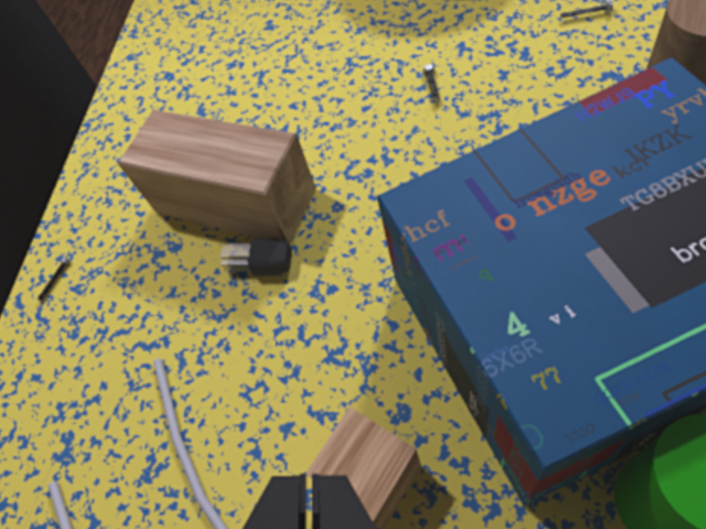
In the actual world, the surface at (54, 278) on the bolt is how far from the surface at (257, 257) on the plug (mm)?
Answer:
About 117 mm.
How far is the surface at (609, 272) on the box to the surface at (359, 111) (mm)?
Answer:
About 186 mm.
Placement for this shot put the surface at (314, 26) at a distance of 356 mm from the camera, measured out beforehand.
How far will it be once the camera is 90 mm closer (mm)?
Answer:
That would be 266 mm.
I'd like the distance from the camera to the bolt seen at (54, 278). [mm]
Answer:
Depth: 290 mm.
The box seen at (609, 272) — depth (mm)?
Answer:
Depth: 177 mm.
